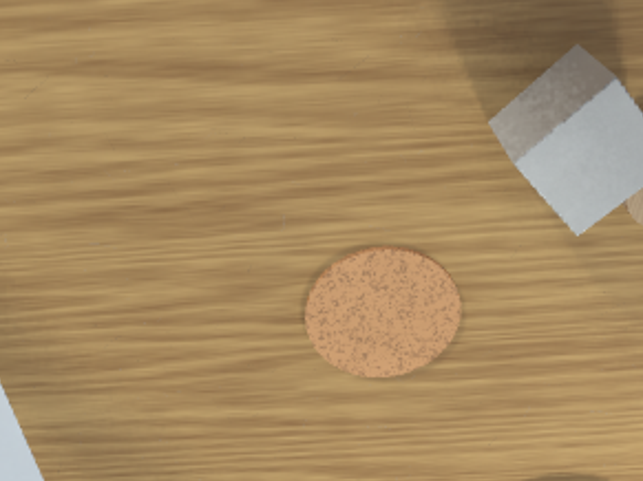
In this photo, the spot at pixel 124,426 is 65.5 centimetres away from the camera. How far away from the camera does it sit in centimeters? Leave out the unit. 65.5
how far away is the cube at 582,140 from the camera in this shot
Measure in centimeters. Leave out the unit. 44.8
